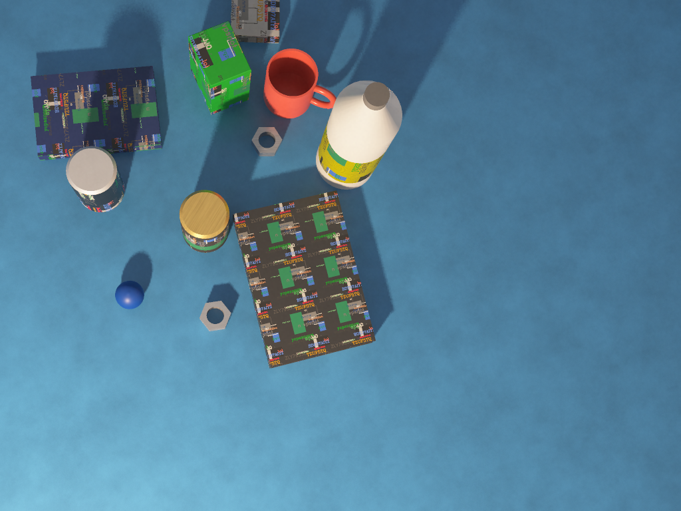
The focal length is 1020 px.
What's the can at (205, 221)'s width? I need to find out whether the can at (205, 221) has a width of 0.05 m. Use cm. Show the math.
Distance ~ 135.2 cm
Edge pixels: (180, 221), (229, 221)
Size in pixels = 229 - 180 = 49 px
Actual size = distance * size in pixels / focal length = 135.2 * 49 / 1020 = 6.5 cm
